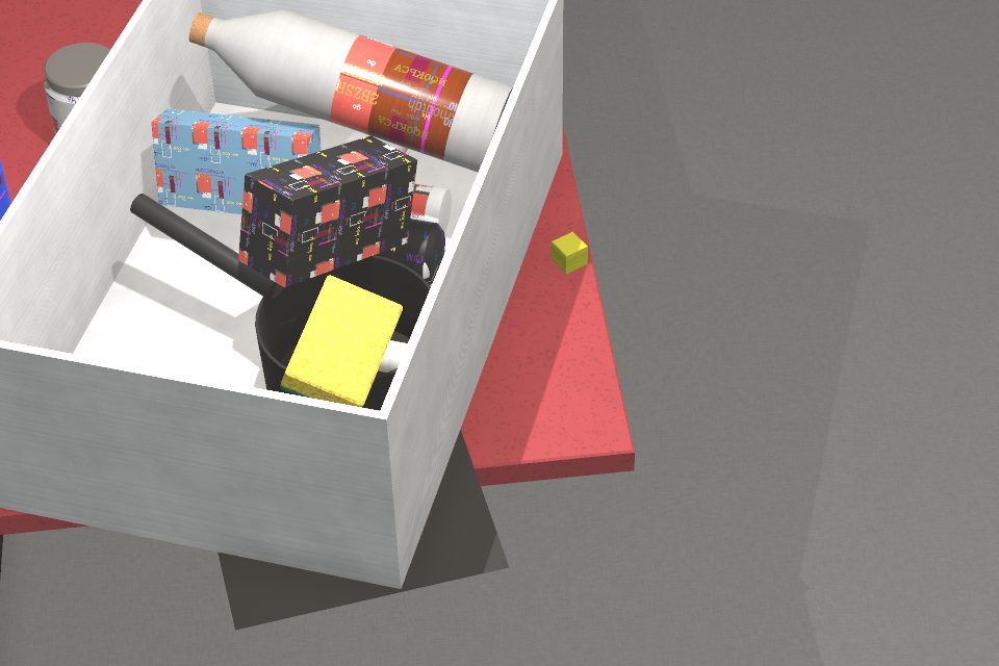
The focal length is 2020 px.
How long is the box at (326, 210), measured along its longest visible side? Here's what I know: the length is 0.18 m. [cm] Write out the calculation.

Physical size: about 18.0 cm (from the question)
There's nothing to calculate: the length is 18.0 cm.
